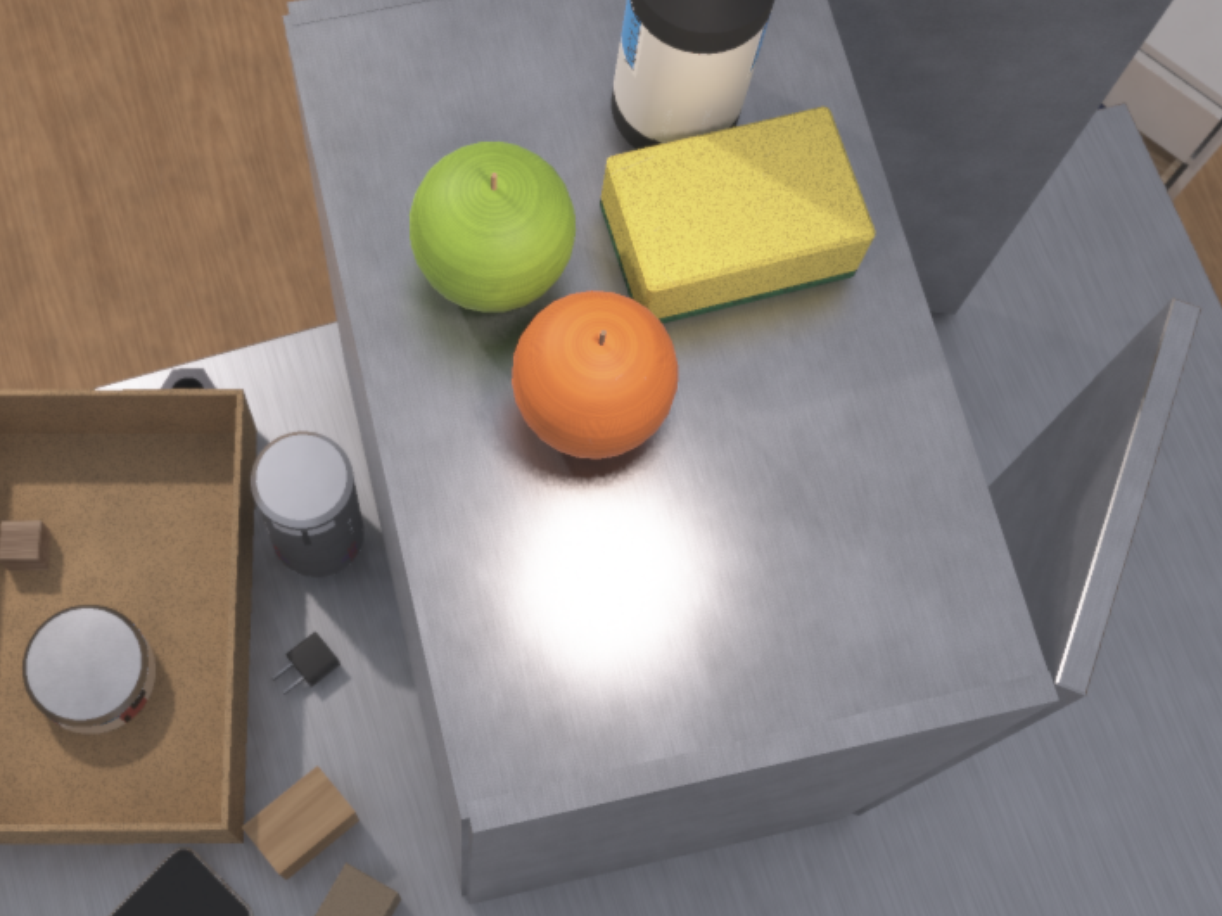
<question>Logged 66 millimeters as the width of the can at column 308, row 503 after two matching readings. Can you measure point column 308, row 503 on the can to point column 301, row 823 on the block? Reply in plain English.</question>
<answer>I get 224 millimeters.</answer>
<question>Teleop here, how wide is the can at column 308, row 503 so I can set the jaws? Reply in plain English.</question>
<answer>66 millimeters</answer>
